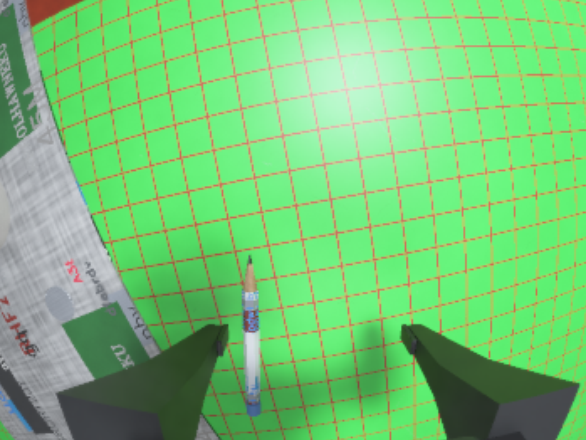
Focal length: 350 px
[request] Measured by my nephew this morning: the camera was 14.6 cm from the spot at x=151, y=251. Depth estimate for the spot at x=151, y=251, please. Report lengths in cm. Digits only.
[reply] 14.6
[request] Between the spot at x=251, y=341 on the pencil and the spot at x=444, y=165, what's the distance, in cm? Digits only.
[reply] 11.2
